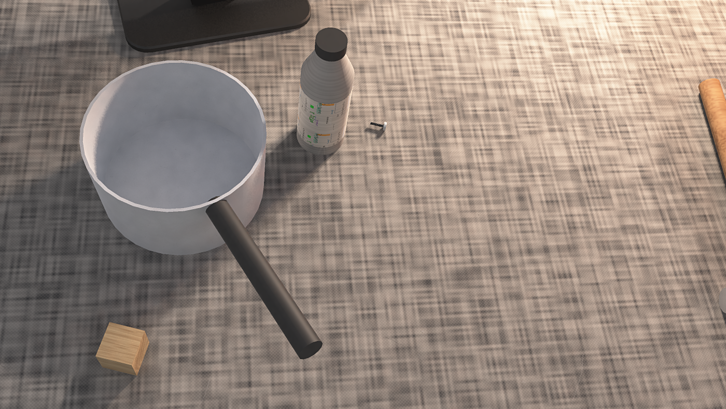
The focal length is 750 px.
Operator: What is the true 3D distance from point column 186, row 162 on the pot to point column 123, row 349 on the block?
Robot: 0.217 metres
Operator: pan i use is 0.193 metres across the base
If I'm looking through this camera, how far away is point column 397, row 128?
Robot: 0.849 metres
